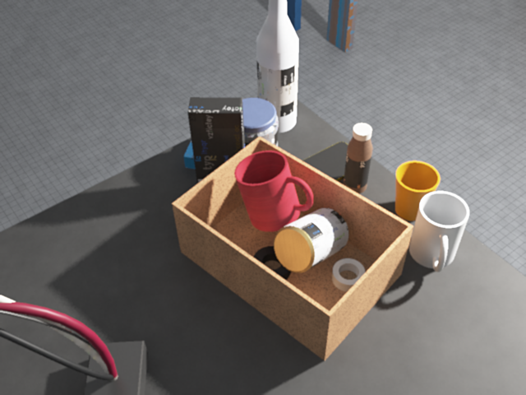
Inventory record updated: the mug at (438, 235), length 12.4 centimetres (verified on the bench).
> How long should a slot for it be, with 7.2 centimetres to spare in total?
19.6 centimetres
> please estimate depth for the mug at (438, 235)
93.3 centimetres
